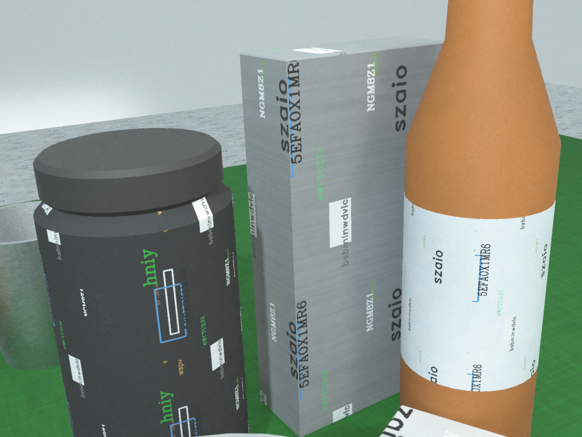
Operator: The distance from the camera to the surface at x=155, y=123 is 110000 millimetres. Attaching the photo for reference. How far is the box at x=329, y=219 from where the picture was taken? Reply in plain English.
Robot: Depth: 283 millimetres.
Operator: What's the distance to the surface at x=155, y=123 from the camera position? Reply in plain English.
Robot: About 4508 millimetres, going by the photo. Is 110000 millimetres a typo?
